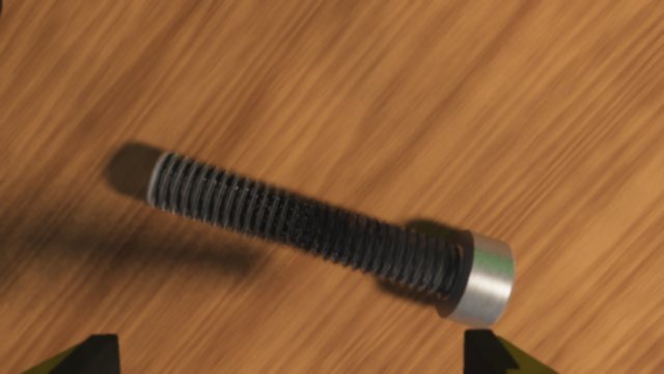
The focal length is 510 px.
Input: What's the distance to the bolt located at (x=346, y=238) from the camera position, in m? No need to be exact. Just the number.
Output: 0.16
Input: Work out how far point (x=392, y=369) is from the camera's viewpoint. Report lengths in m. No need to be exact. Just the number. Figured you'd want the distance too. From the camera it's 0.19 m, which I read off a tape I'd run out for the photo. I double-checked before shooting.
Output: 0.19
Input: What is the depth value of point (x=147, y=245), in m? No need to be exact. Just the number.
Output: 0.18
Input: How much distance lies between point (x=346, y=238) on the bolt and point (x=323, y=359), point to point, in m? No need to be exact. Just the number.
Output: 0.06
